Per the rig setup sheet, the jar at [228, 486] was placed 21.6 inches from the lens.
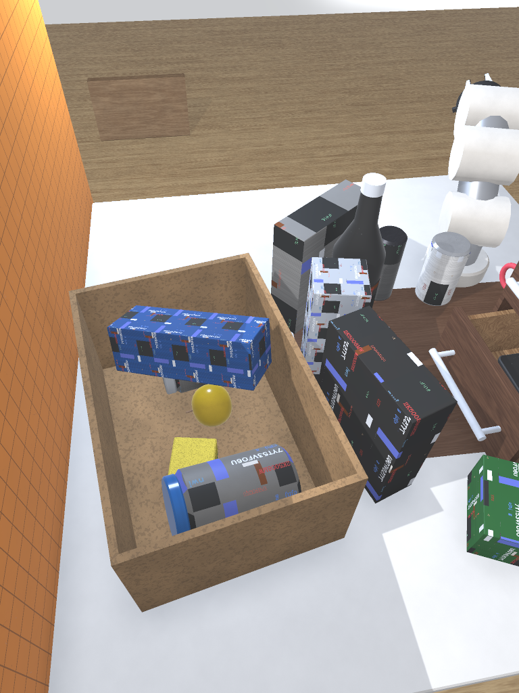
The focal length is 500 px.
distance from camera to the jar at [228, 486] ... 21.6 inches
